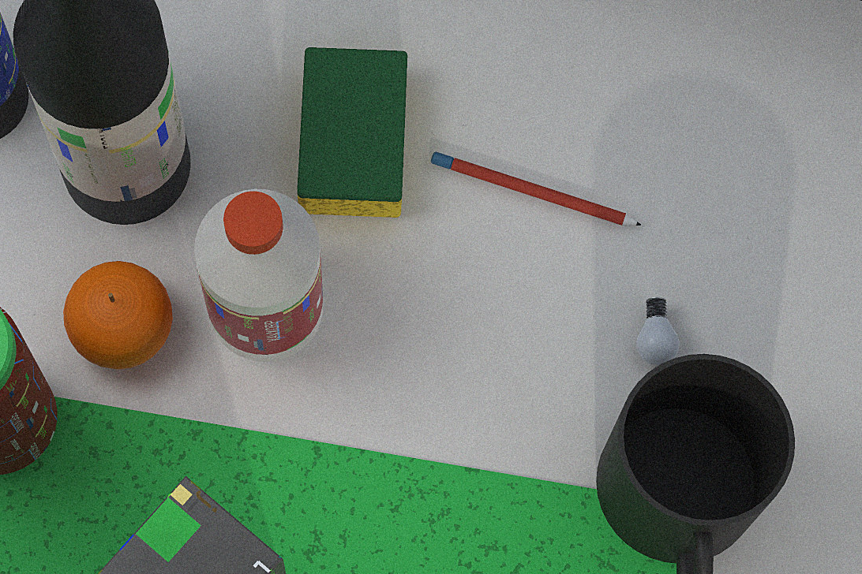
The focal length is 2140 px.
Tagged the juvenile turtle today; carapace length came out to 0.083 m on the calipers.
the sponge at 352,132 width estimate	0.059 m
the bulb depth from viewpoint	1.208 m
